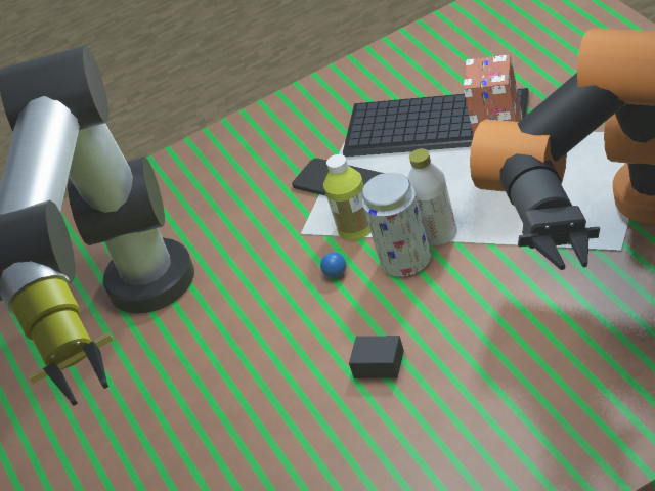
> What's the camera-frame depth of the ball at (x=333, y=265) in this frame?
2.3 m
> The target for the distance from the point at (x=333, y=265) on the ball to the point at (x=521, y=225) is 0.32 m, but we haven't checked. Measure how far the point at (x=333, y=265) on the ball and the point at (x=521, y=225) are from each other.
0.29 m
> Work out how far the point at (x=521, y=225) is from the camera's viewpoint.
2.32 m
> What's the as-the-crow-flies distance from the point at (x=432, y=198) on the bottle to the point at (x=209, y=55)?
2.25 m
